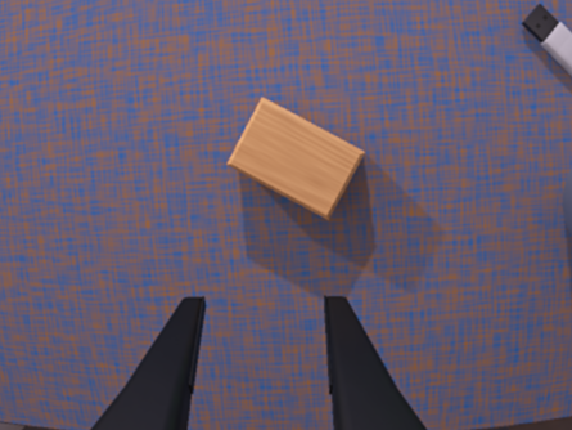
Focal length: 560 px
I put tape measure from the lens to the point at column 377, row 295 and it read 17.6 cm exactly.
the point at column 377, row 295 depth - 17.6 cm
